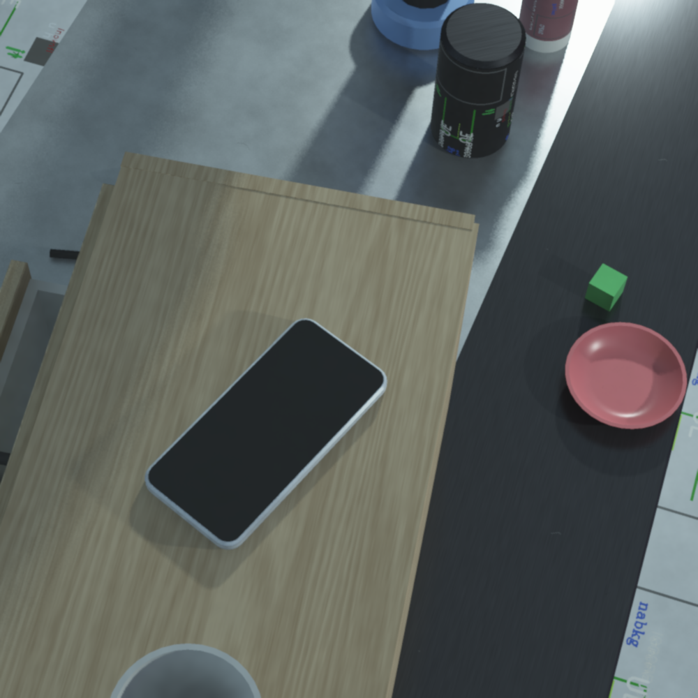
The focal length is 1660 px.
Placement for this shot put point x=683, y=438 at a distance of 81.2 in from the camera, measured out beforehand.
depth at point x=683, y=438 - 81.2 in
